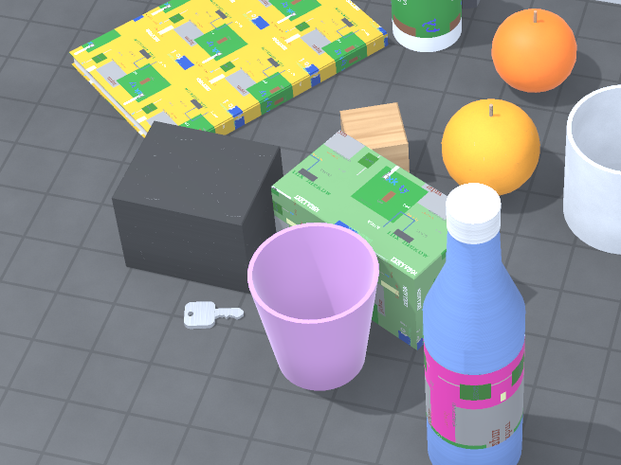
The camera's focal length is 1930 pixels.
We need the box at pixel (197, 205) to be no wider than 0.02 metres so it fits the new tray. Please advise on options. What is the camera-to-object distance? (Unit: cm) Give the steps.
Physical size: about 10.9 cm
Endpoints: (116, 189), (274, 222)
Size in pixels = sqrt((274 - 116)^2 + (222 - 189)^2) = 161 px
Distance = focal length * physical size / size in pixels = 1930 * 10.9 / 161 = 130.7 cm
